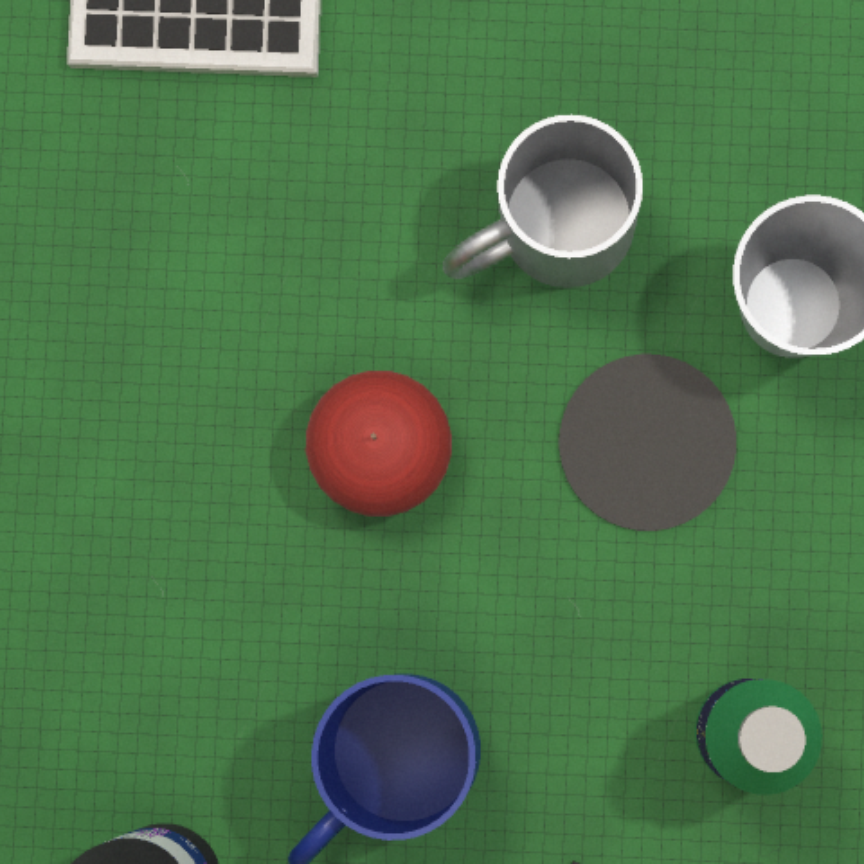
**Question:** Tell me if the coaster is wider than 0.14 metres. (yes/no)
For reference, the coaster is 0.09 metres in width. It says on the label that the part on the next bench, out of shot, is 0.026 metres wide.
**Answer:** no

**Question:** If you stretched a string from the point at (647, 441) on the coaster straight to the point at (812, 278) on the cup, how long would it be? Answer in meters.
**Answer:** around 0.12 metres

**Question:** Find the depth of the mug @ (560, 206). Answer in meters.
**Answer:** around 1.35 metres

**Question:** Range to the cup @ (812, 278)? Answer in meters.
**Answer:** around 1.34 metres

